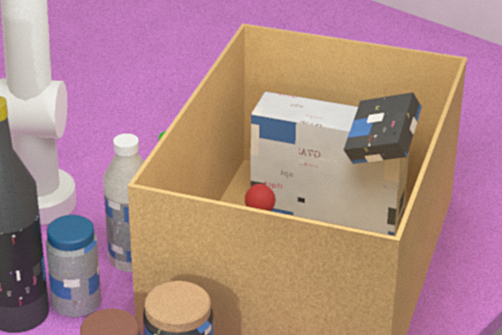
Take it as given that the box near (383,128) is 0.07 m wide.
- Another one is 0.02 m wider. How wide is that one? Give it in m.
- 0.09 m
